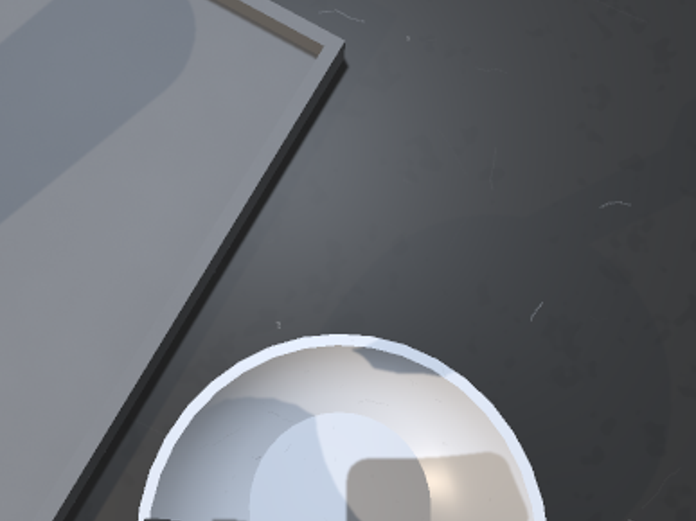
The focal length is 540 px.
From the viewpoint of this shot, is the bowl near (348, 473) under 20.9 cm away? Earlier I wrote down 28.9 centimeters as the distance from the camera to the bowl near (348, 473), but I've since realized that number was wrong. yes
